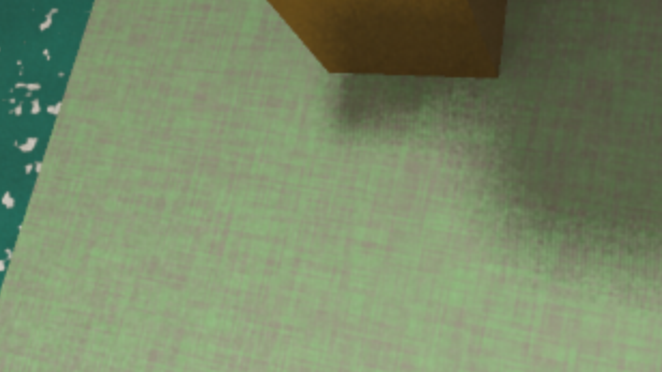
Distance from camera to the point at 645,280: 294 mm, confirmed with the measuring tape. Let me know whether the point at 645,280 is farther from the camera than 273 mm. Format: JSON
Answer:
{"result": true}
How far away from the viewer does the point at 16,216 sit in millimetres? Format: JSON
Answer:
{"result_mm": 377}
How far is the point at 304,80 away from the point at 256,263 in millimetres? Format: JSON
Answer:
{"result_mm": 71}
